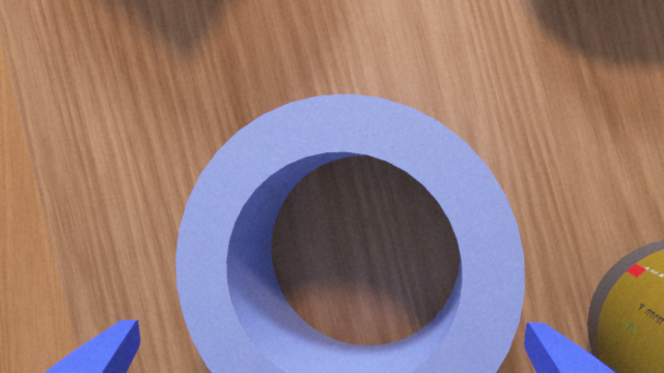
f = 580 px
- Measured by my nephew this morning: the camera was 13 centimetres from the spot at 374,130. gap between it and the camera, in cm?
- 13 centimetres.
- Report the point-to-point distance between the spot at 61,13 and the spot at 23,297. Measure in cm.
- 9 centimetres.
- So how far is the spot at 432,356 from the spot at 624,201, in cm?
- 7 centimetres.
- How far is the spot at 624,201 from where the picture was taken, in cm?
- 15 centimetres.
